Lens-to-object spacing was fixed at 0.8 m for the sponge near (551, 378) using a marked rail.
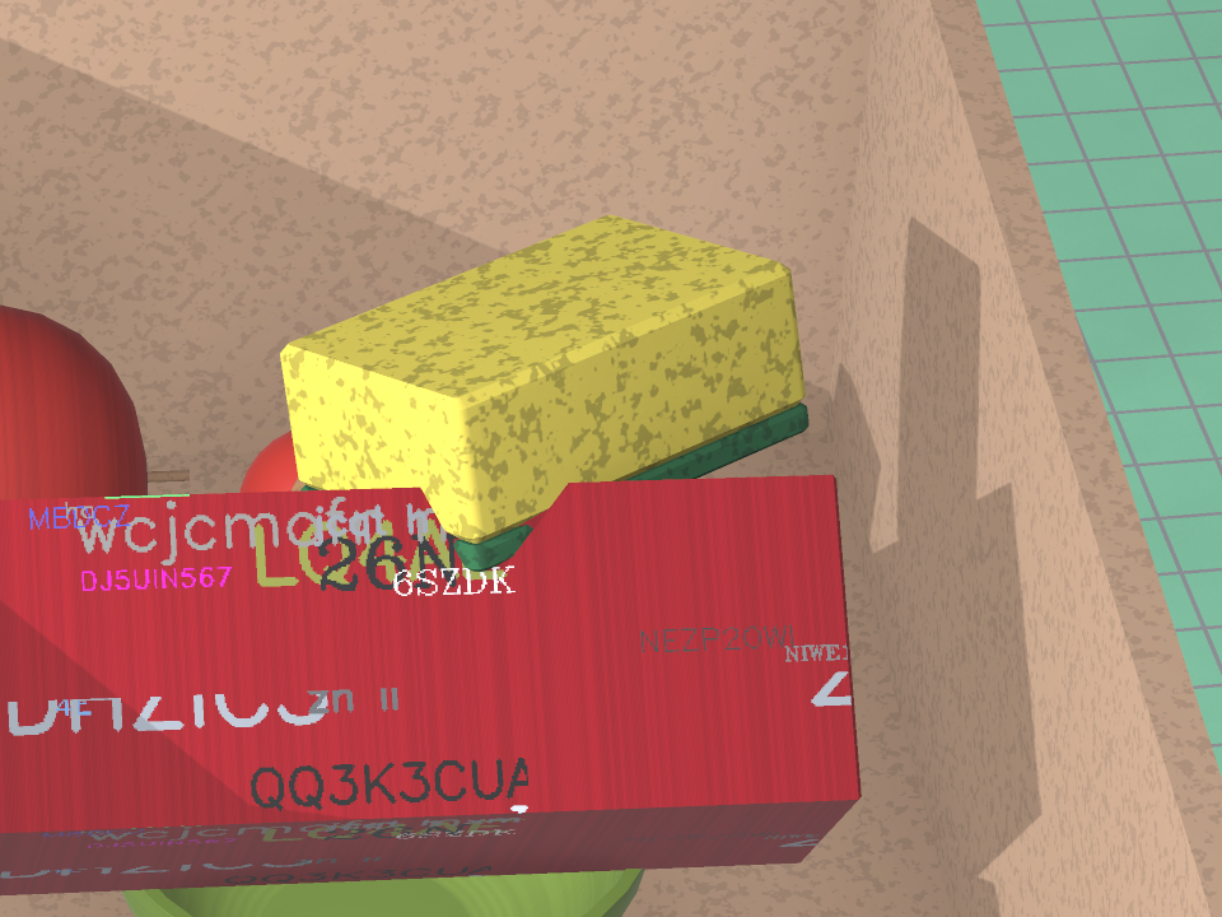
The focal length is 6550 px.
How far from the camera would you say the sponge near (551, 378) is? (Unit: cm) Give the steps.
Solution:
Depth ≈ 80.0 cm (given)
No estimate is needed, so the answer is 80.0 cm.
